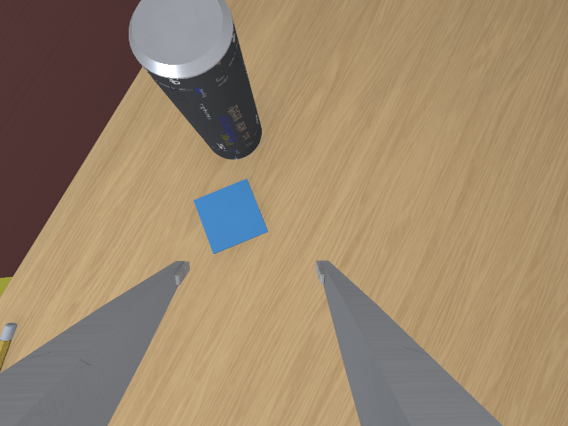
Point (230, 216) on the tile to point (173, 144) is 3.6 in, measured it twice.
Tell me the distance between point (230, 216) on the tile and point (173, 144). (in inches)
3.6 in

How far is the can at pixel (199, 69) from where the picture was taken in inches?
5.2 in

